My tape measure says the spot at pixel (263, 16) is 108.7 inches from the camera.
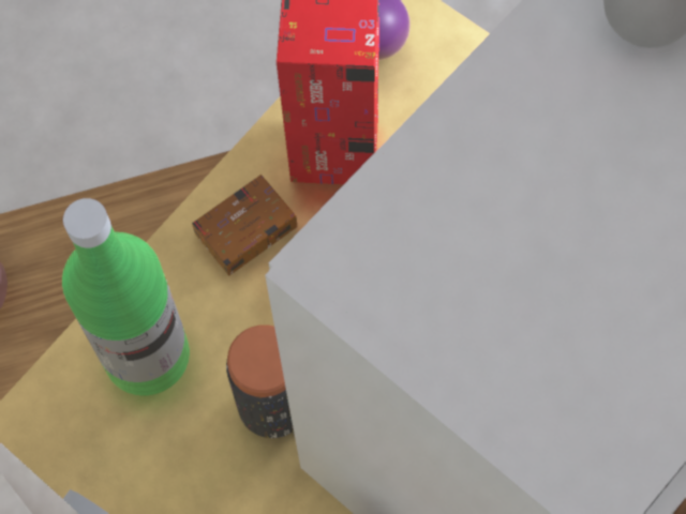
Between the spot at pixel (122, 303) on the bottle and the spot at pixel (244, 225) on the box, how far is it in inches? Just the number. 10.8
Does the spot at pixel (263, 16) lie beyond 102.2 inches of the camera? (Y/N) Y
